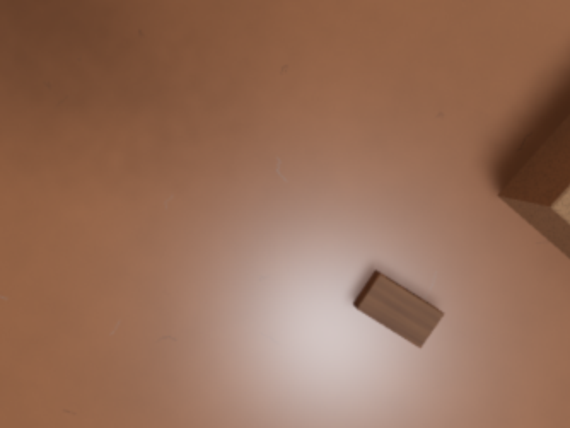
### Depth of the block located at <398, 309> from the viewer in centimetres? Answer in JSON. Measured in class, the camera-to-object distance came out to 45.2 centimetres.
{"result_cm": 45.2}

